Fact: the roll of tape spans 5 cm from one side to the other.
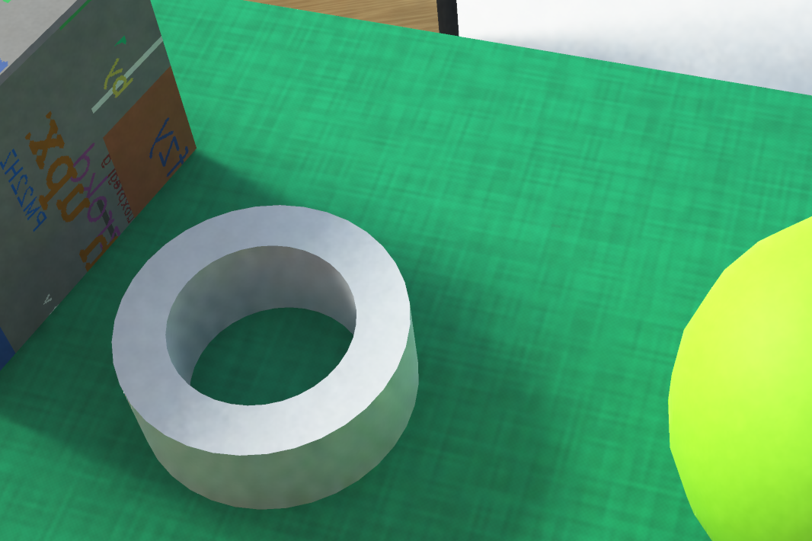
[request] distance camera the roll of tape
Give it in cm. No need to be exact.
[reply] 25 cm
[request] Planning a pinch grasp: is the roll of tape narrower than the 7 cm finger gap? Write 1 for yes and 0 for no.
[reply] 1
